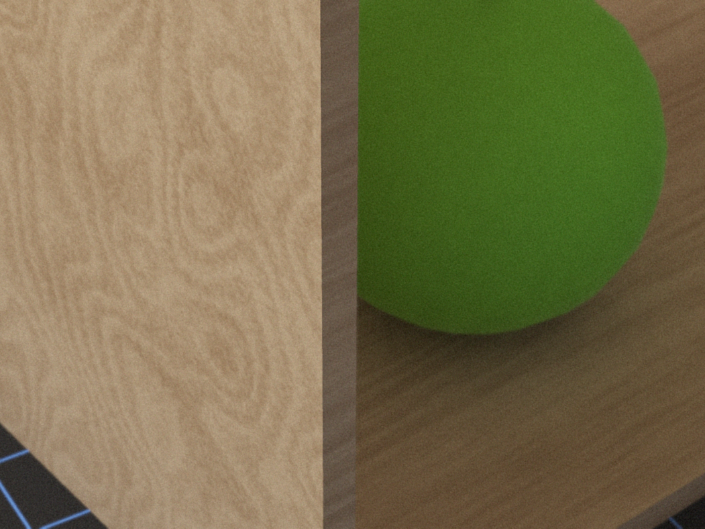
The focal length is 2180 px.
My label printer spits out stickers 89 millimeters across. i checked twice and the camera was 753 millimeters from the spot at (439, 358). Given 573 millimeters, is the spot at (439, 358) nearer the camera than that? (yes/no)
no
